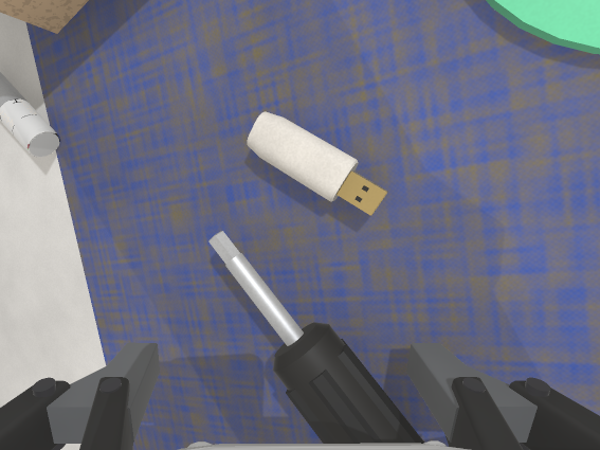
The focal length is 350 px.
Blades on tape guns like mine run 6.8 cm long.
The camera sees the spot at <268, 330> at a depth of 13.1 cm.
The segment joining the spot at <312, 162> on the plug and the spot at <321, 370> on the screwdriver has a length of 6.1 cm.
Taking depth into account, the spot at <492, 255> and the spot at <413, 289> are 2.3 cm apart.
